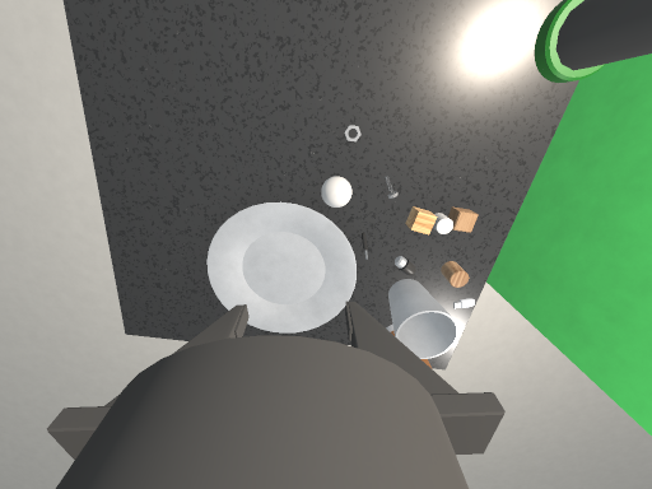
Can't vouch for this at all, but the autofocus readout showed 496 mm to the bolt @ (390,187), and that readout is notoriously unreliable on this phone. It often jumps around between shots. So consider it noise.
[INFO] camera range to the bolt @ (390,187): 376 mm.
